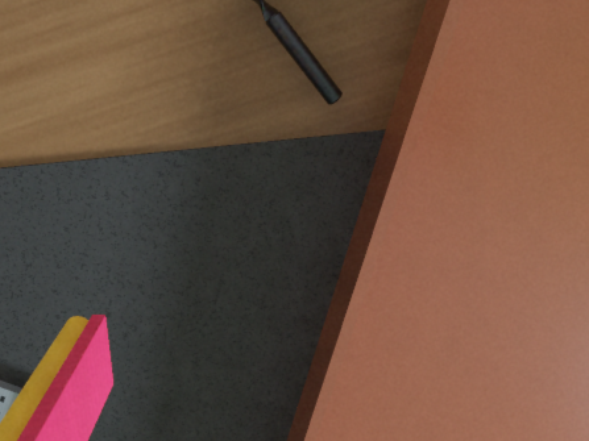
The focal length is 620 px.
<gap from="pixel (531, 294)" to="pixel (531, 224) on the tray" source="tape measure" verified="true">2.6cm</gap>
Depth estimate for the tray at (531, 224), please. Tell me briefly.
Depth: 20.1cm.
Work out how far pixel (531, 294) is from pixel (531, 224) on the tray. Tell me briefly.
2.6cm, going by the figure you gave.
